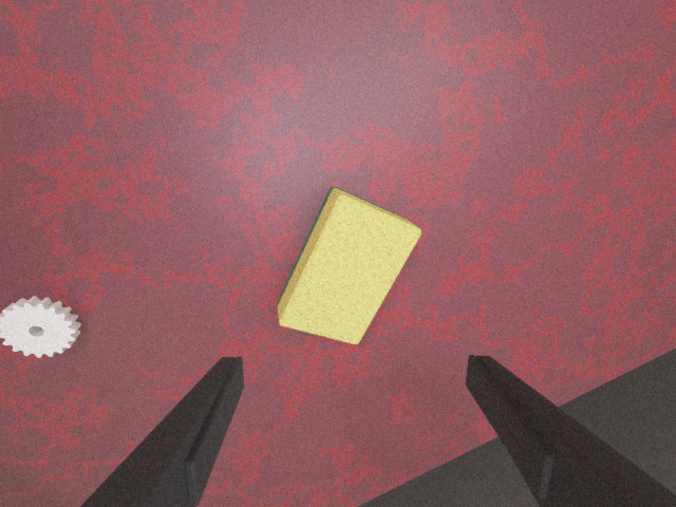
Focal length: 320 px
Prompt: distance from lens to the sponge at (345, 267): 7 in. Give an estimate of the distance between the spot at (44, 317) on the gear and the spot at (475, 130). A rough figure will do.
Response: around 10 in

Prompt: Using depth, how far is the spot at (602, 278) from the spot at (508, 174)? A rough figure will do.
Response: around 6 in

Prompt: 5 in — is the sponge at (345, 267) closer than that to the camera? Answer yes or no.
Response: no

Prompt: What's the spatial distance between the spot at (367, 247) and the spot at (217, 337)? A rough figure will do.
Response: around 4 in

